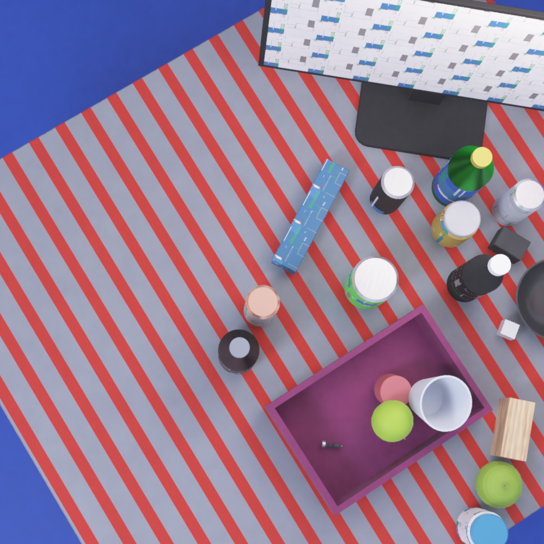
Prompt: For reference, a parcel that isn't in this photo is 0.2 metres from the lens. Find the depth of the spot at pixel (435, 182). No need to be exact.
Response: Around 1.7 metres.

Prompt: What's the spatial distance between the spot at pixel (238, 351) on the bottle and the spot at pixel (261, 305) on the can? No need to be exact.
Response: roughly 0.1 metres

